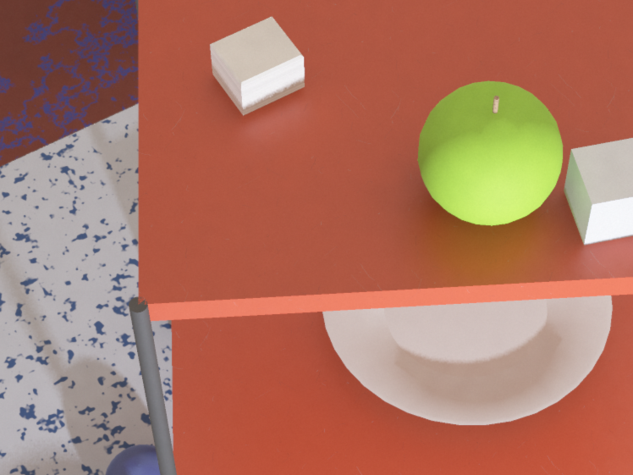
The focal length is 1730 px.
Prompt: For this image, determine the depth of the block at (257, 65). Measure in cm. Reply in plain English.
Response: In camera coordinates, the block at (257, 65) has a depth of 88.4 centimetres.

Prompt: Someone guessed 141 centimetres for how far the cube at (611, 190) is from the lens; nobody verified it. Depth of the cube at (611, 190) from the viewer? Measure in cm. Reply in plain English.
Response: The camera sees the cube at (611, 190) at a depth of 82.6 centimetres.

